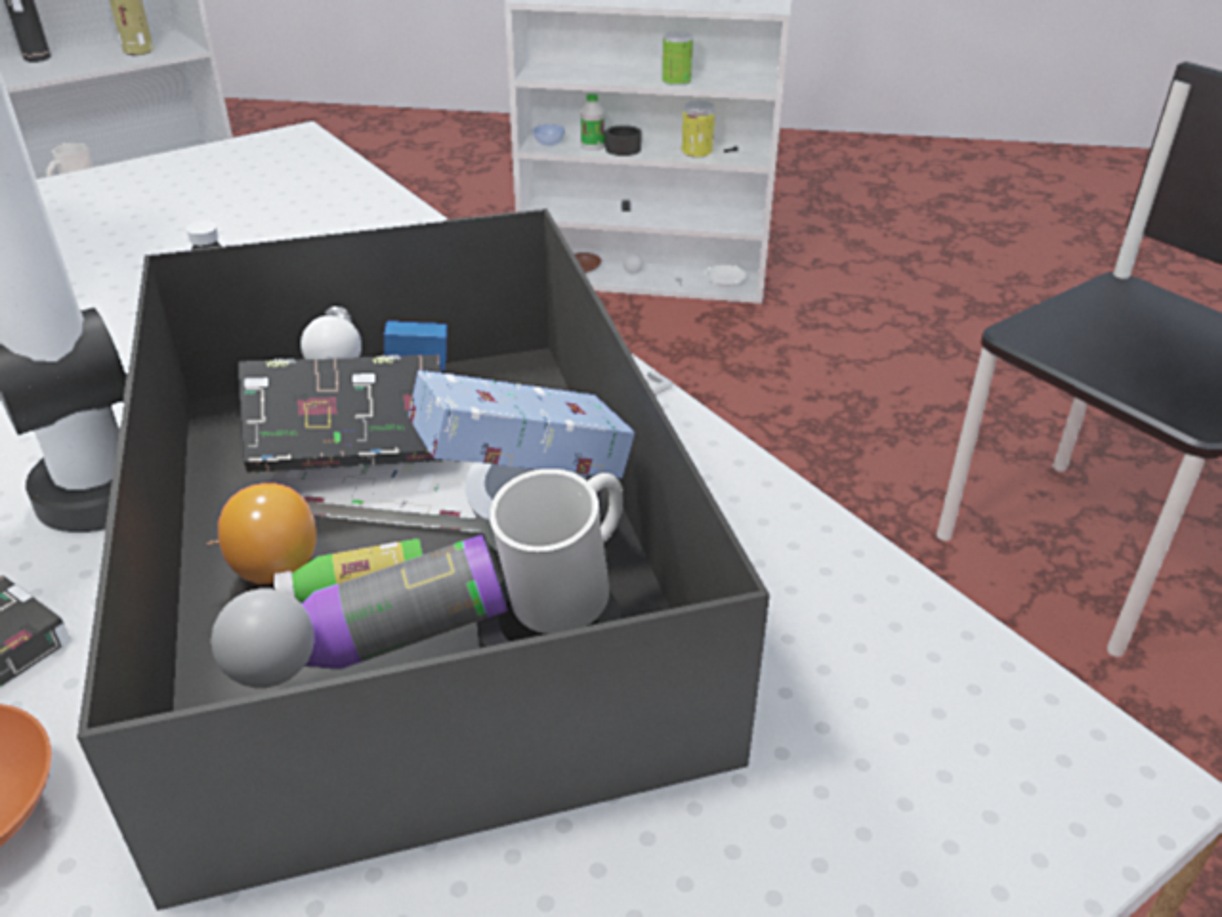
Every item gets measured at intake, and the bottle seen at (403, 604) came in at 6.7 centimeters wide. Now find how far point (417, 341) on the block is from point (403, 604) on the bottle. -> Approximately 40 centimeters
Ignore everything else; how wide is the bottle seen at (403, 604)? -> 6.7 centimeters
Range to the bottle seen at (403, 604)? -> Approximately 90.4 centimeters
